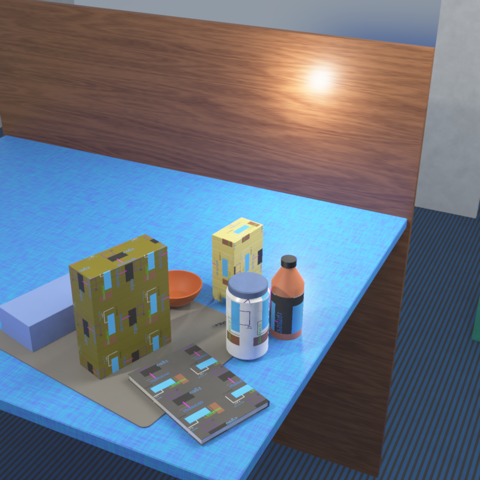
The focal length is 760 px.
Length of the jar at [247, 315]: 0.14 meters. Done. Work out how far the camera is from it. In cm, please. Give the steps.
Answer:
Physical size ≈ 14.0 cm, as given
Edge pixels: (247, 272), (247, 359)
Size in pixels = 359 − 272 = 87 px
Depth = focal length × physical size / size in pixels = 760 × 14.0 / 87 = 122.3 cm
